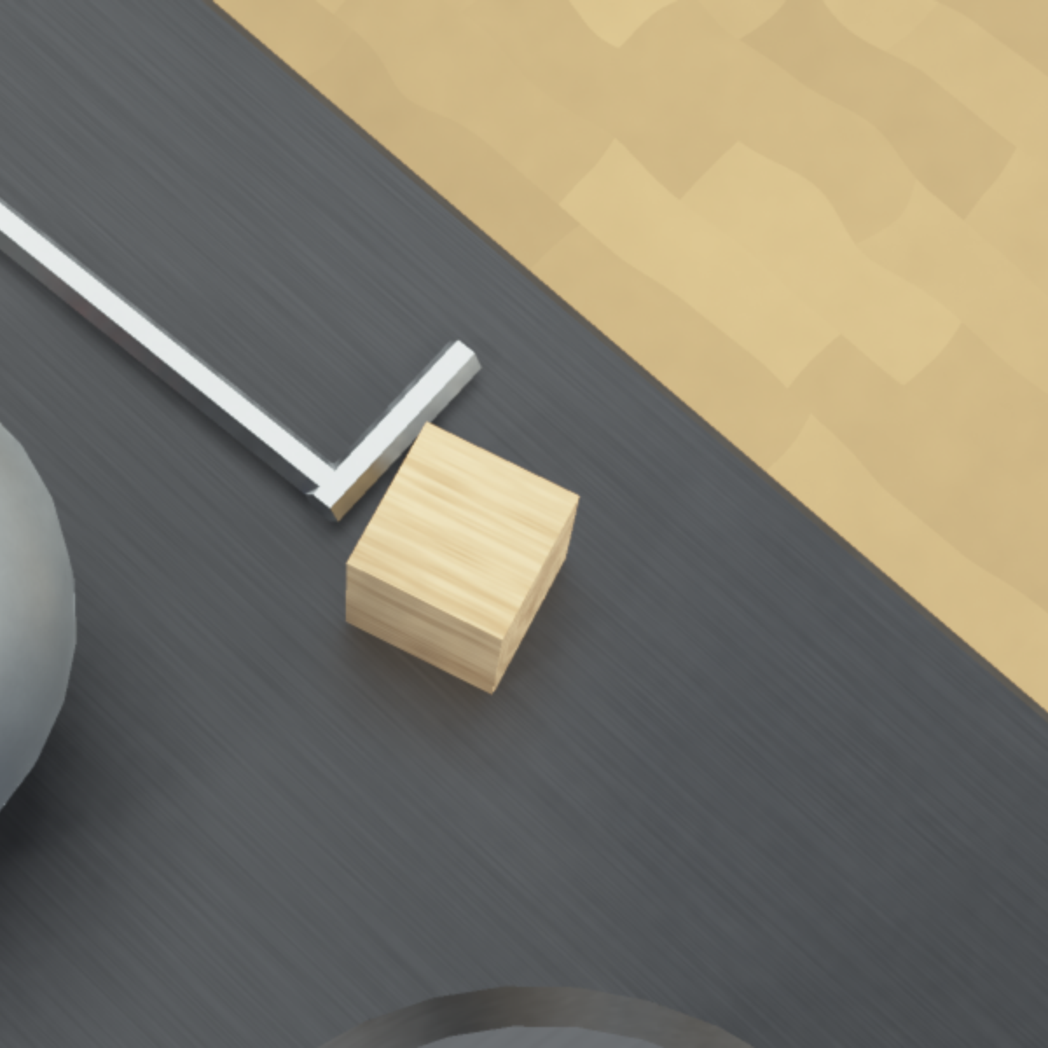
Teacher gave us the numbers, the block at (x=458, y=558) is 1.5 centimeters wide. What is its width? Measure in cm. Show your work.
True size ≈ 1.5 cm (from the question)
There's nothing to calculate: the width is 1.5 cm.
